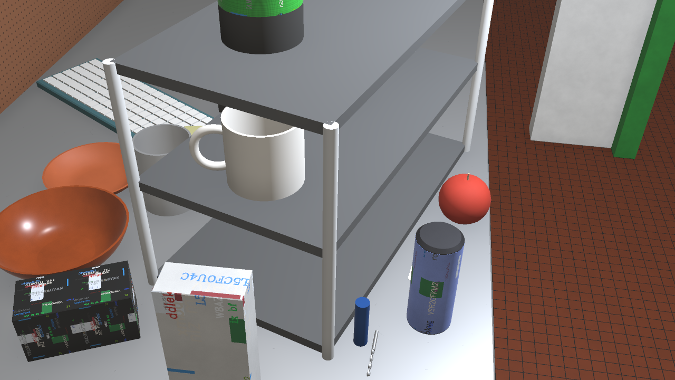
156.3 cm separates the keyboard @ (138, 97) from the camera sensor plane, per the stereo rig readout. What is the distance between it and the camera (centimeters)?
156.3 cm
